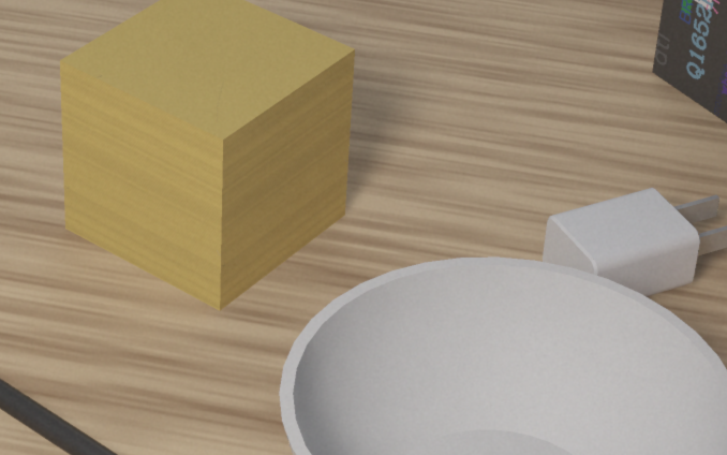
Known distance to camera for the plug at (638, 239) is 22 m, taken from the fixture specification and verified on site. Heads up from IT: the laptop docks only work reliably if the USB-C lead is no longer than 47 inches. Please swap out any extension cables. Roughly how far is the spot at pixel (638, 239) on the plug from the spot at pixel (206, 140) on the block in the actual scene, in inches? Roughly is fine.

Approx. 5 inches.

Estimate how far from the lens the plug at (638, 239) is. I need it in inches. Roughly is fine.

Roughly 22 inches. The 22 m figure must have the wrong number or unit.

